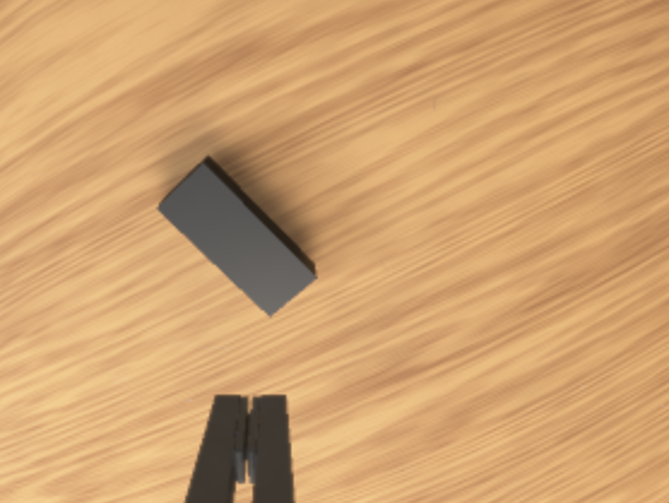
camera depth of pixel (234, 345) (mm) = 260
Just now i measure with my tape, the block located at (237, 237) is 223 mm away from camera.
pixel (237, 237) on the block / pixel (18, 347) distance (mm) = 135
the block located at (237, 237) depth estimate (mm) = 223
